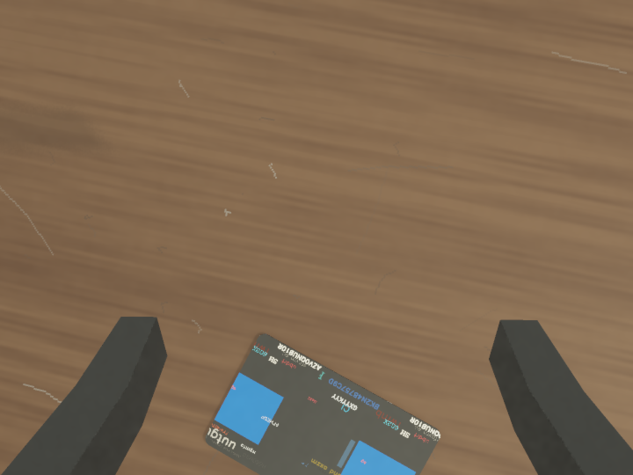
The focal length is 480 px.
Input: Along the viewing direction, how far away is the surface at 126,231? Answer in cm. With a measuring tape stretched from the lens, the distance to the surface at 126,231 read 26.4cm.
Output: 26.4cm
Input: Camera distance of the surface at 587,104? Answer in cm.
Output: Around 24.5cm
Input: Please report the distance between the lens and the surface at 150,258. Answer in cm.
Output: Around 26.3cm
